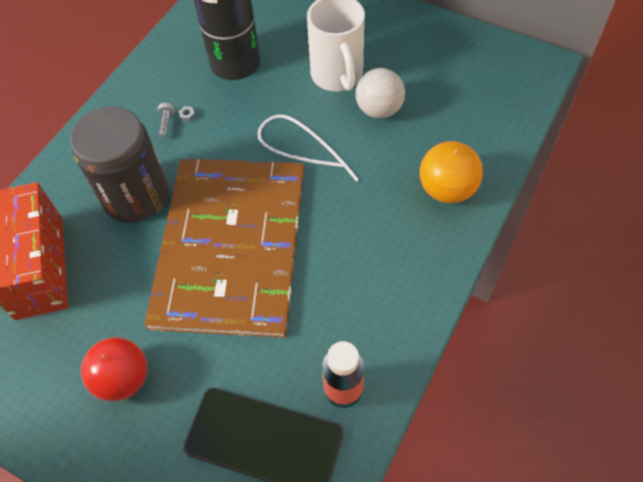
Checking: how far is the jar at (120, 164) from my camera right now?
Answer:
779 mm.
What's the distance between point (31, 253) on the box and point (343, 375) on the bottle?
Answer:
379 mm.
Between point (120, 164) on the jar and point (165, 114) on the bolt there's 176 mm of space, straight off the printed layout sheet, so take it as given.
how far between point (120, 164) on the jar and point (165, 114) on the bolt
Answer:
176 mm.
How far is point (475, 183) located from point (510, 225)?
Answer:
598 mm.
